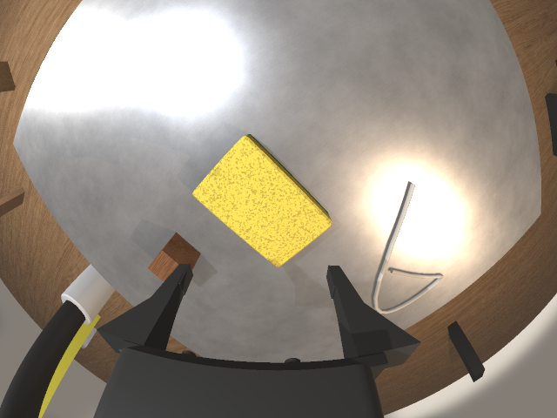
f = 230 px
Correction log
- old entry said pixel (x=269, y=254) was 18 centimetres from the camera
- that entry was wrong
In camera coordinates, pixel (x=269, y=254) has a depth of 22 centimetres.
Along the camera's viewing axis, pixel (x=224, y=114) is 19.1 centimetres out.
